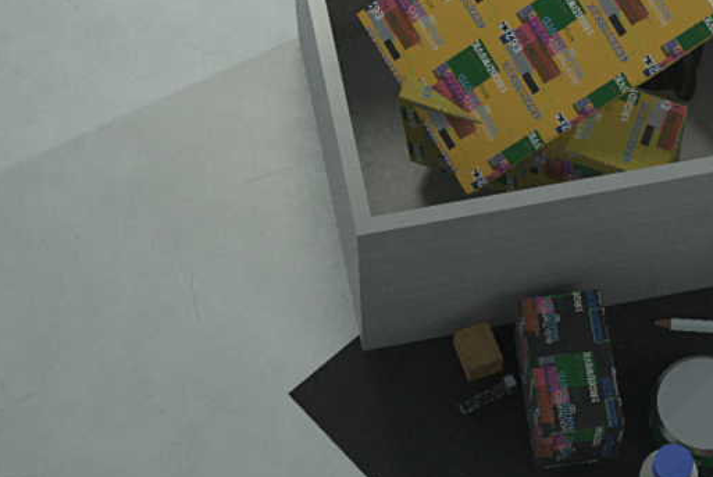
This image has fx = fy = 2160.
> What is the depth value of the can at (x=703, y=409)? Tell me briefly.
The z-distance from the camera to the can at (x=703, y=409) is 169 centimeters.
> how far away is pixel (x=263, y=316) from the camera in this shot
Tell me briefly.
The distance between the lens and pixel (x=263, y=316) is 177 centimeters.
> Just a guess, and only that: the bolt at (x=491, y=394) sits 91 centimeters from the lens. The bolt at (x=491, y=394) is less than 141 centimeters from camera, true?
no
